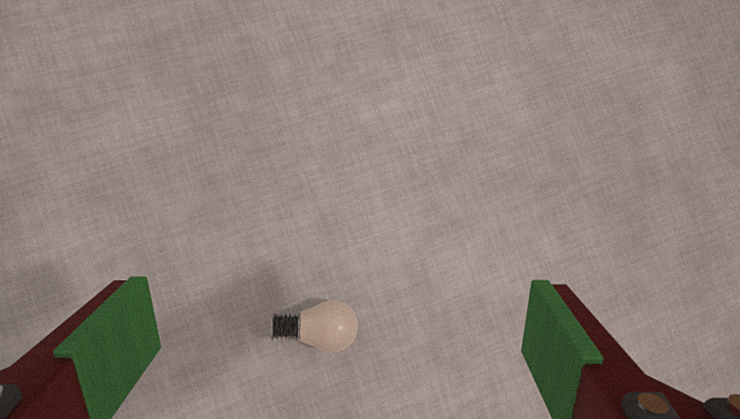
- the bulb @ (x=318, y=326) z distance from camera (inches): 8
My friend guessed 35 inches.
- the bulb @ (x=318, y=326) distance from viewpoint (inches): 8
